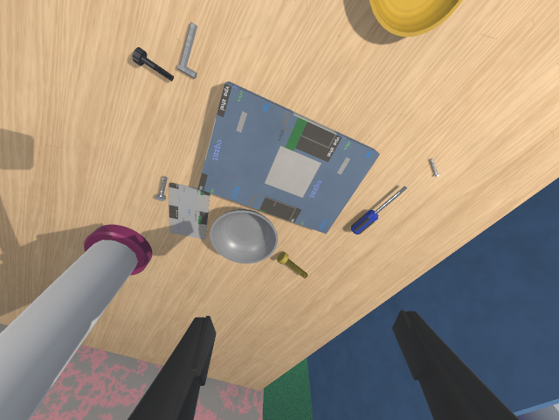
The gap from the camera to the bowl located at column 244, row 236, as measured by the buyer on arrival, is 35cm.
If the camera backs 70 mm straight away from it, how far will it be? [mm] 420 mm.
